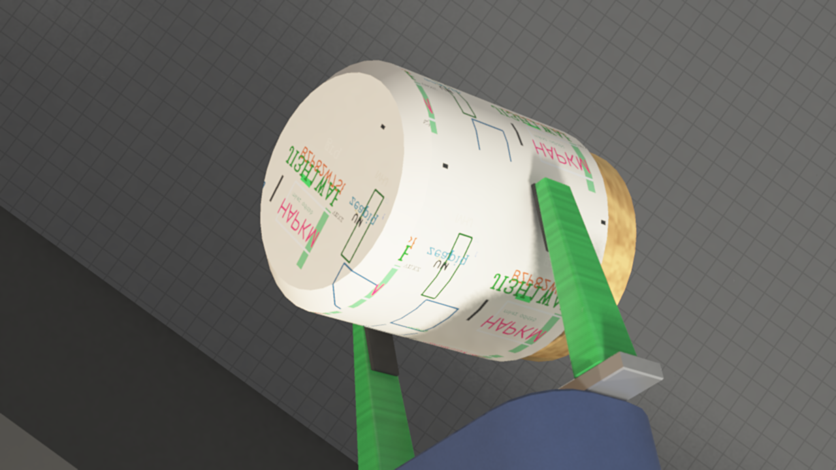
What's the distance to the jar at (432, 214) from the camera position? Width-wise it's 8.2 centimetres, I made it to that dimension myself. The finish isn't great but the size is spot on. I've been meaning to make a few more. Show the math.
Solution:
Real size = 8.2 cm, as given
Endpoints: (416, 339), (482, 99)
Size in pixels = sqrt((482 - 416)^2 + (339 - 99)^2) = 249 px
Focal length ≈ 1780 px
Depth = focal length * real size / size in pixels = 1780 * 8.2 / 249 = 58.6 cm
